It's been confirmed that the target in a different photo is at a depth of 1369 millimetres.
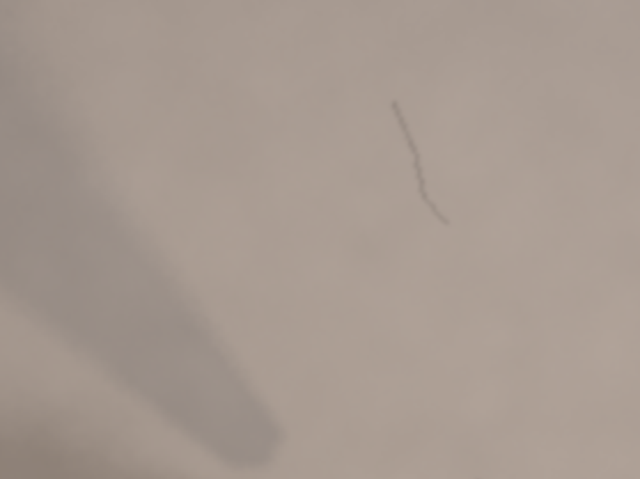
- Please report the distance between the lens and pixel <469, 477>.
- 166 millimetres
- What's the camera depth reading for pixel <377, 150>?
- 133 millimetres
